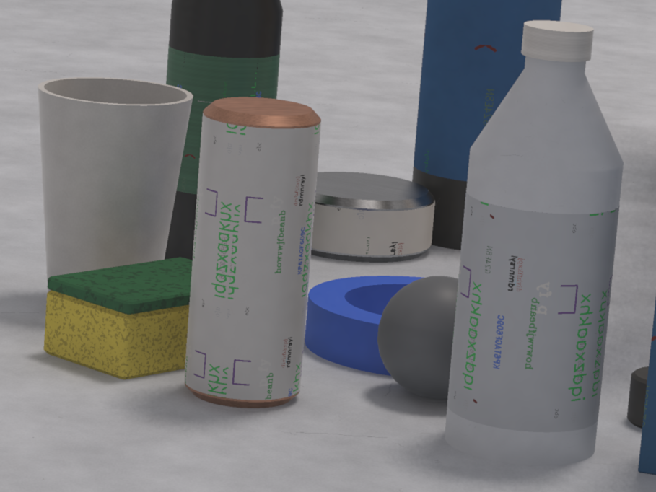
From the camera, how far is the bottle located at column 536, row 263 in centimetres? The camera is 131 centimetres from the bottle located at column 536, row 263.
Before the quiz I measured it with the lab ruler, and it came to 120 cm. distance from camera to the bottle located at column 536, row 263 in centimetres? Depth: 120 centimetres.
